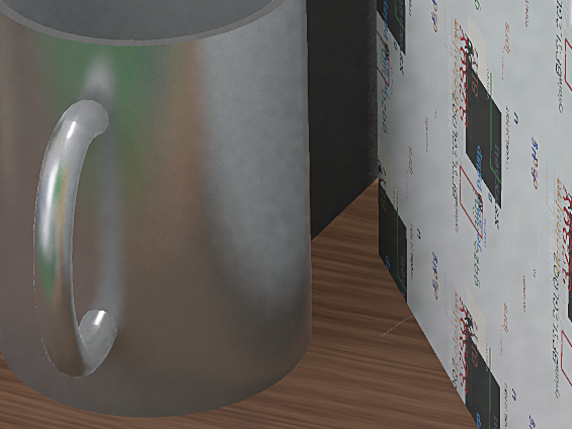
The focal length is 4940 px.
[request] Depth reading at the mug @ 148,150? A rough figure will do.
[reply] 1.3 m.
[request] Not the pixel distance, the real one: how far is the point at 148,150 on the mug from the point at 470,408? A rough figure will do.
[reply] 0.1 m.
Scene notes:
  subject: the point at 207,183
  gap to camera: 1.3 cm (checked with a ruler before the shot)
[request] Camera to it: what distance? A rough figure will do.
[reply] About 1.3 m, going by the photo. Is 1.3 cm a typo?
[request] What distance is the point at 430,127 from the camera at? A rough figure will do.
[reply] 1.3 m.
